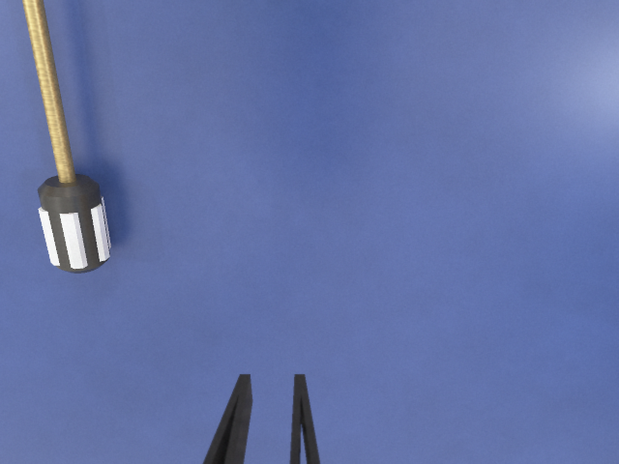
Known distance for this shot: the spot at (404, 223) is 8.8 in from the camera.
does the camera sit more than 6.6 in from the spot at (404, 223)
yes
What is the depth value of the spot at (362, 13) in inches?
7
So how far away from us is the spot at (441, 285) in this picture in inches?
9.5
